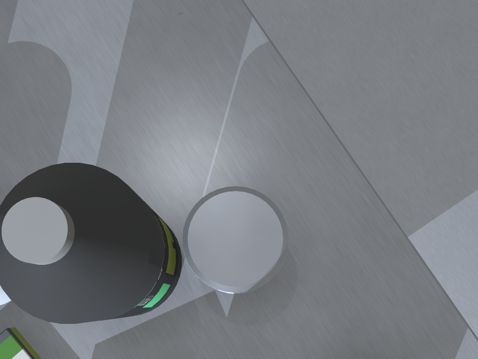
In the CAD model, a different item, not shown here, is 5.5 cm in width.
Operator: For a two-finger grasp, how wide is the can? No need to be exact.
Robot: Just about 7 cm.
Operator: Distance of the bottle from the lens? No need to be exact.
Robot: Approximately 41 cm.
